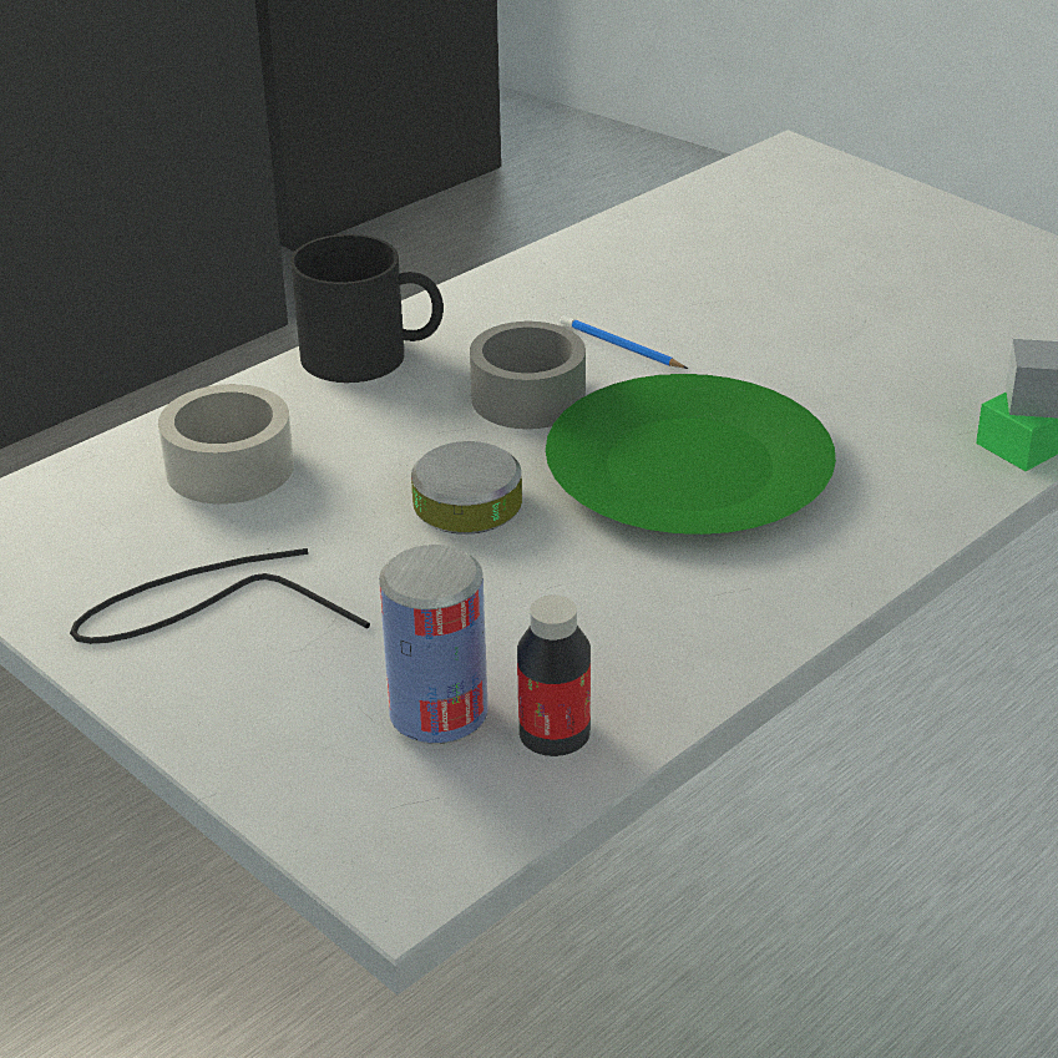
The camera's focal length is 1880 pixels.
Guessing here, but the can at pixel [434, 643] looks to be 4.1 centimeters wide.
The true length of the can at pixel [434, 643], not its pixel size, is 13.2 centimeters.
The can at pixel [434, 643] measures 6.4 centimeters across.
